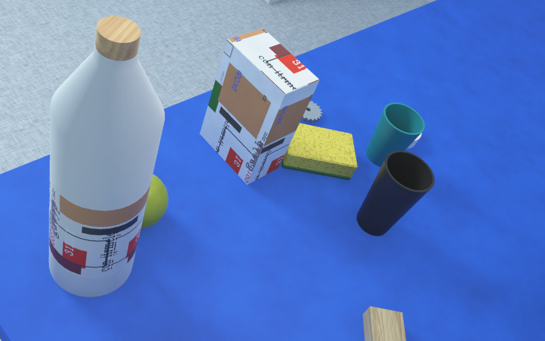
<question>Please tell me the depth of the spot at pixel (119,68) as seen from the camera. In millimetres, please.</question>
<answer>around 398 mm</answer>
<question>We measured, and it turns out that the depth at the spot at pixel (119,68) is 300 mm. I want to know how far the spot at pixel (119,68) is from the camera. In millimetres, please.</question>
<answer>300 mm</answer>
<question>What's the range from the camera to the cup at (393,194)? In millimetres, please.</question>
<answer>around 519 mm</answer>
